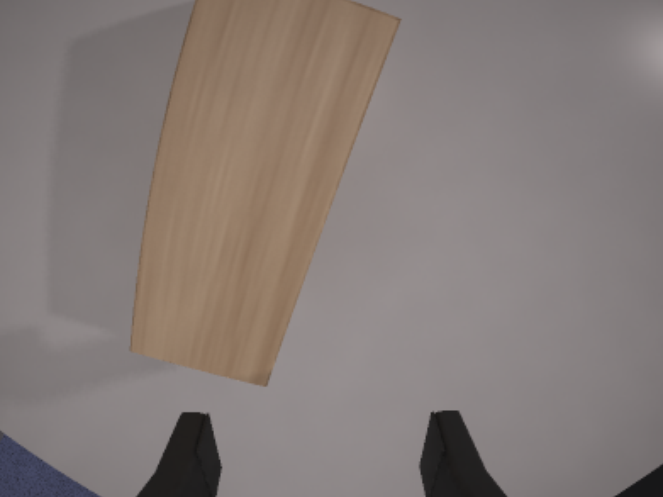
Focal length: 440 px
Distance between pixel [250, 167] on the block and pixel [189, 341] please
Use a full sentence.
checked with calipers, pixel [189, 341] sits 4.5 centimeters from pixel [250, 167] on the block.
The direct distance between pixel [250, 167] on the block and pixel [189, 341] works out to 4.5 centimeters.

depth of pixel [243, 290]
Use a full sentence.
Measured from the camera, pixel [243, 290] is 9.5 centimeters away.

